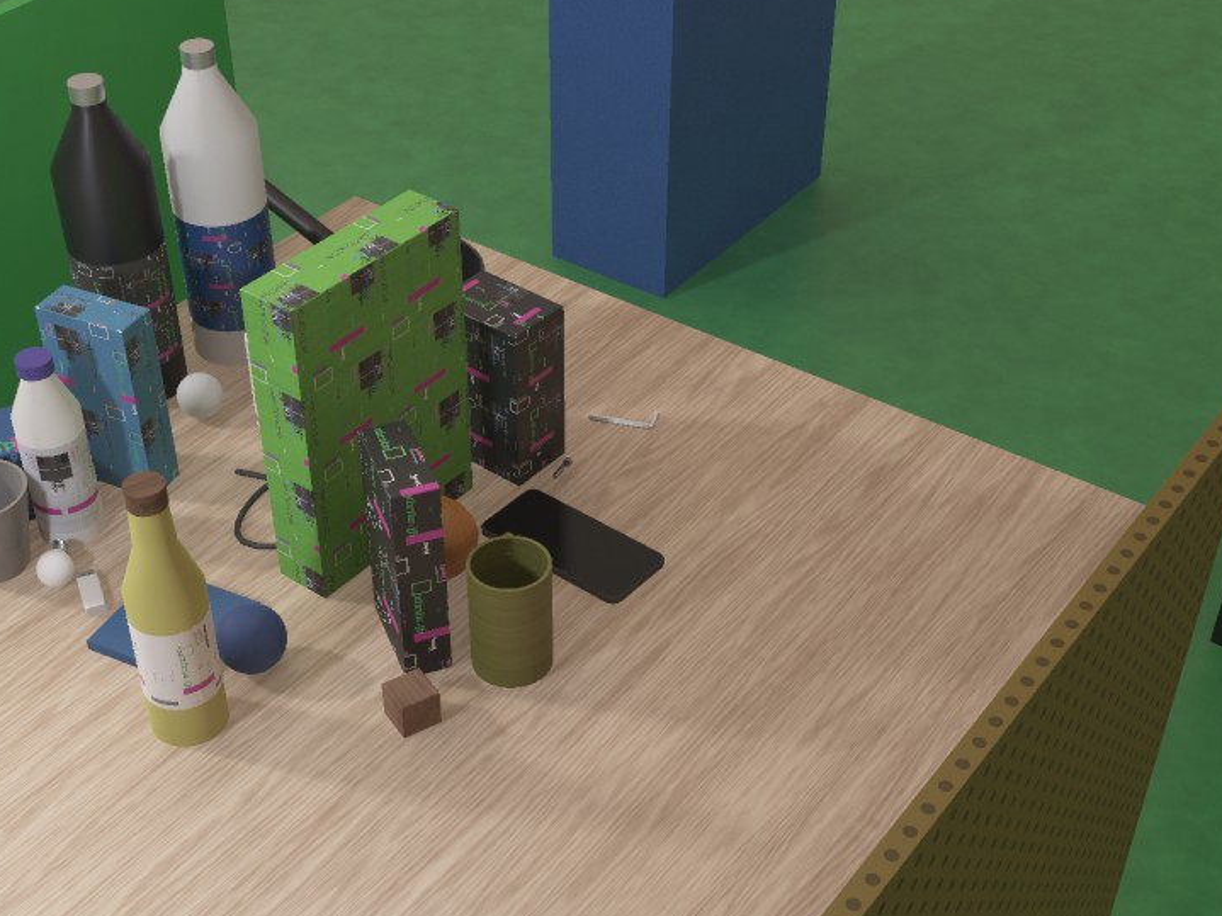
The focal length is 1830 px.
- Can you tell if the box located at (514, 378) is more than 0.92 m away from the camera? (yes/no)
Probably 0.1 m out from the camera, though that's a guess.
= Yes
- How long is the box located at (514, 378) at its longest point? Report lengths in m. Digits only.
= 0.18
